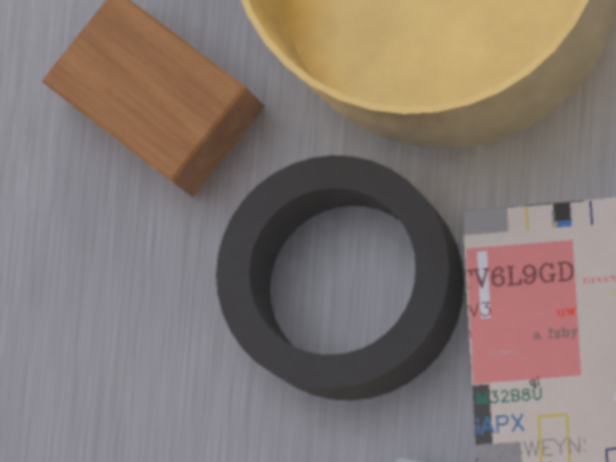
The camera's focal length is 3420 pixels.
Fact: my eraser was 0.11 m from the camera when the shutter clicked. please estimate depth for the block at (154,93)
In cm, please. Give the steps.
Actual span ≈ 5.4 cm
Edge pixels: (117, 140), (190, 45)
Span in pixels = sqrt((190 - 117)^2 + (140 - 45)^2) = 120 px
Depth = focal length * actual span / span in pixels = 3420 * 5.4 / 120 = 153.9 cm
